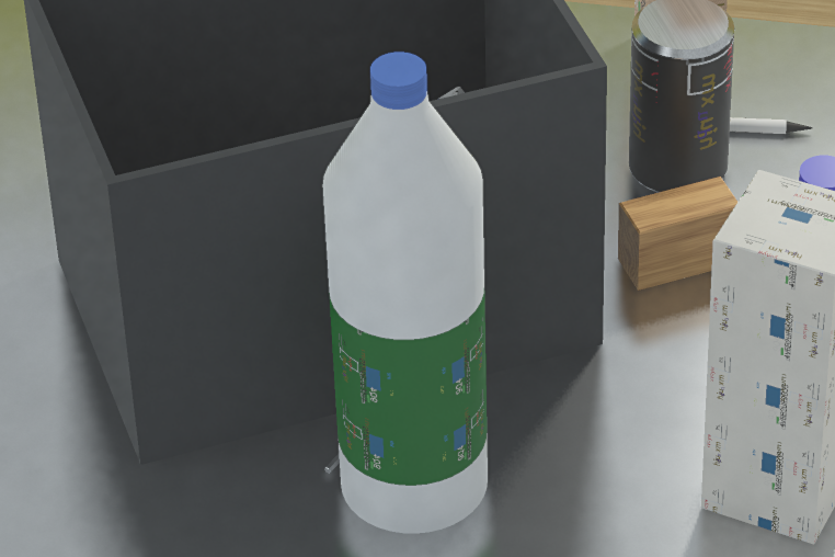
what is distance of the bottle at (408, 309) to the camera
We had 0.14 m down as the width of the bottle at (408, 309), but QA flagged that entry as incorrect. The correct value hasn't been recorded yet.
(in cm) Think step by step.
True size ≈ 8.6 cm
Endpoints: (329, 294), (483, 291)
Size in pixels = √((483 − 329)² + (294 − 291)²) = 154 px
Focal length ≈ 3150 px
Distance from the camera = focal length × true size ÷ size in pixels = 3150 × 8.6 ÷ 154 = 175.9 cm
